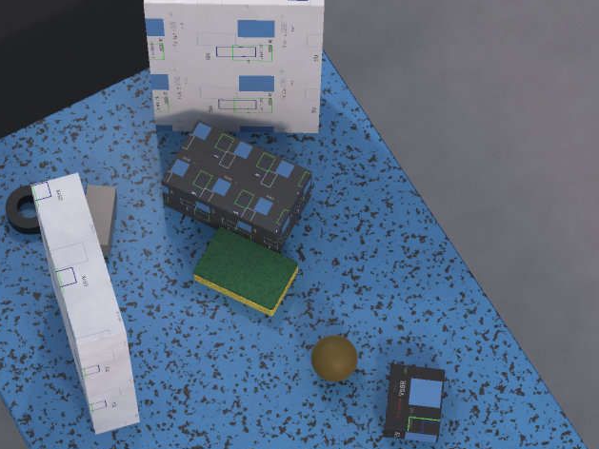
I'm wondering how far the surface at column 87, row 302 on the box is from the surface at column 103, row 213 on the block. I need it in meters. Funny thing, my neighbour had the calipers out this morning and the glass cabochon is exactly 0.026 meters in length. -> approx 0.34 meters
